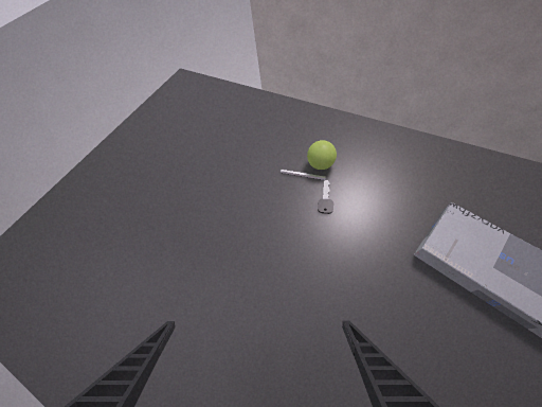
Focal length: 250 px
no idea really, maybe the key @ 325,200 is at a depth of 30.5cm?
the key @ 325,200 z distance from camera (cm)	35.3
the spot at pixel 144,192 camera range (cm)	39.4
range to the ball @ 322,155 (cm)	35
